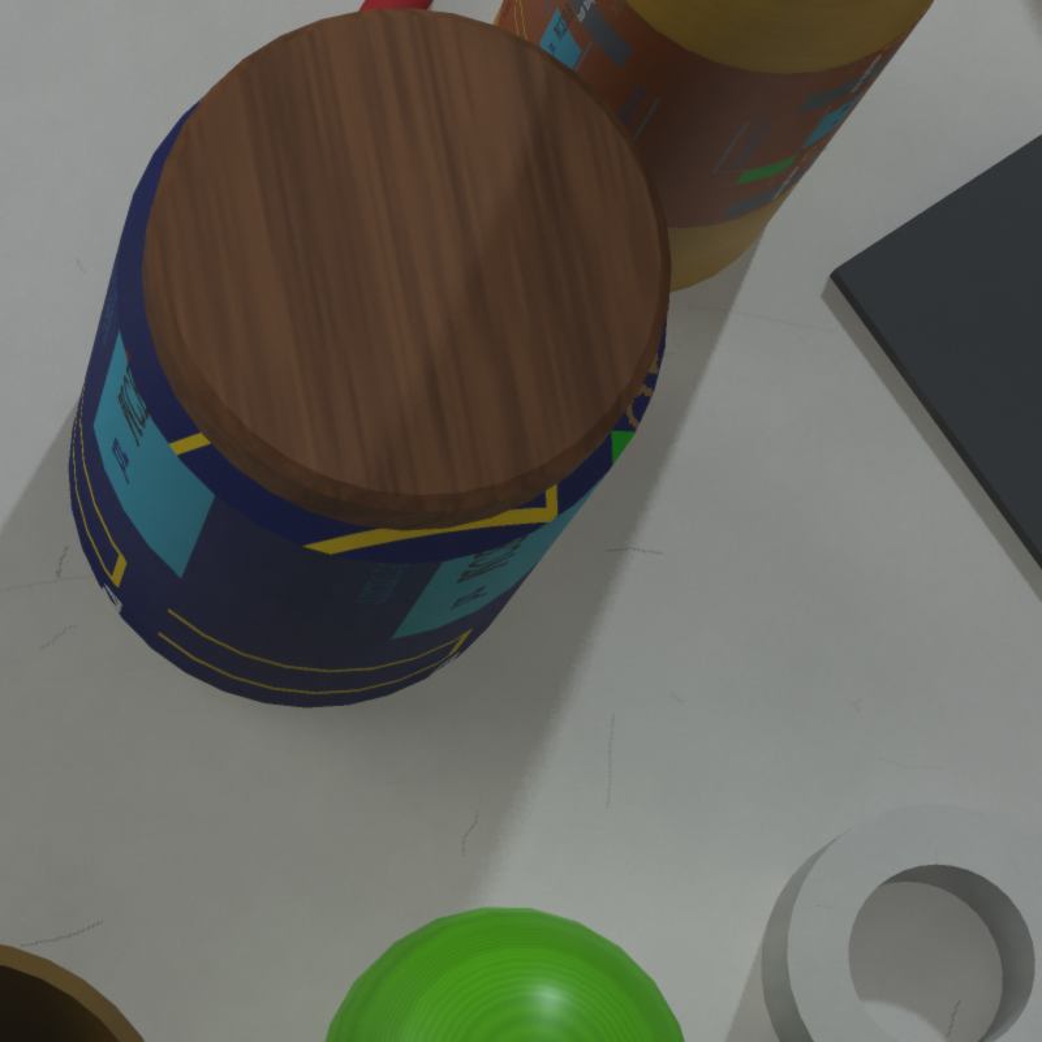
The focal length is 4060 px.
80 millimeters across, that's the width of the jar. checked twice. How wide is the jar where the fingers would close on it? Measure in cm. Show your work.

True size = 8.0 cm (given)
So the width is 8.0 cm.
